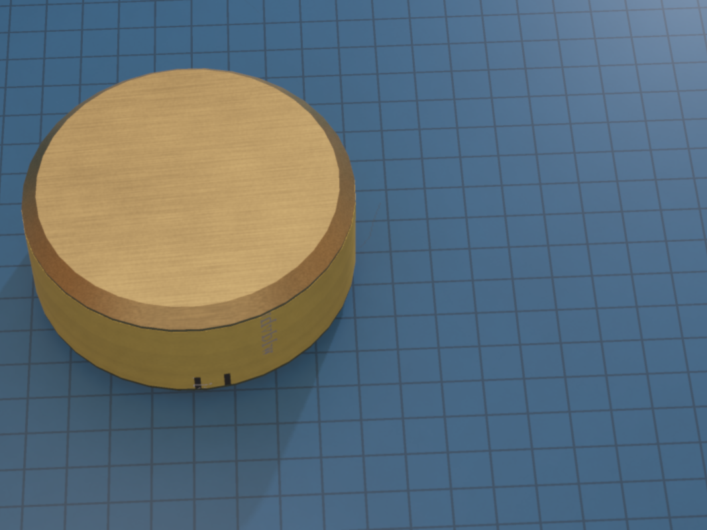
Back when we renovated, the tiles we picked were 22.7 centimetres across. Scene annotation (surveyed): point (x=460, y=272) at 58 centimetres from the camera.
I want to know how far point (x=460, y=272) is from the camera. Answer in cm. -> 58 cm
